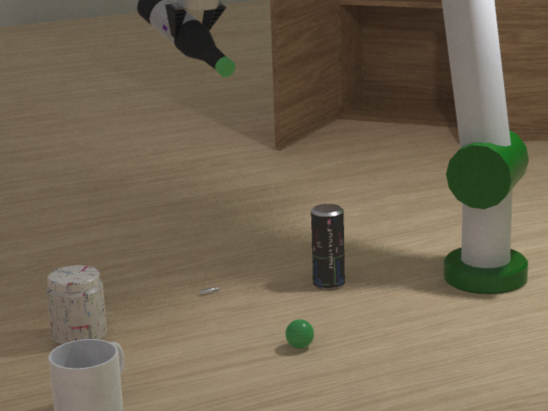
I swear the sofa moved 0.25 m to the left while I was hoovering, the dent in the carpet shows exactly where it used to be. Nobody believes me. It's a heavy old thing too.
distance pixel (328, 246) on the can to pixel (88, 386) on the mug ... 0.54 m.
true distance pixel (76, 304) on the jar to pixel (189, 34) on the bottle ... 0.53 m.
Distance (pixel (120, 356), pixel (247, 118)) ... 1.43 m.
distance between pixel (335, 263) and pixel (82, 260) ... 0.47 m.
